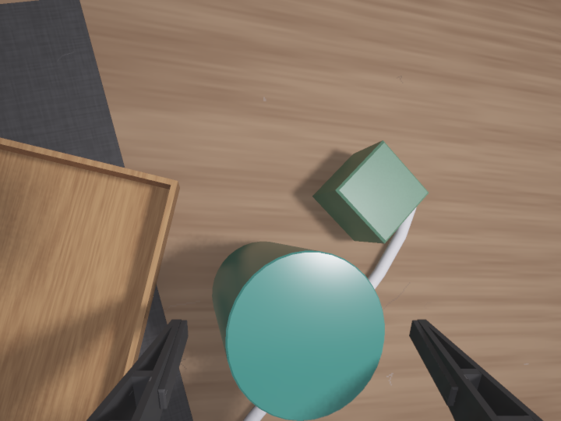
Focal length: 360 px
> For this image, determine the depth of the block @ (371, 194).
16.2 cm
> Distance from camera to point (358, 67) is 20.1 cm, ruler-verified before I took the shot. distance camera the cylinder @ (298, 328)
10.8 cm
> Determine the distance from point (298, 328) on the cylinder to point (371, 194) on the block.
7.8 cm
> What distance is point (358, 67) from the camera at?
20.1 cm
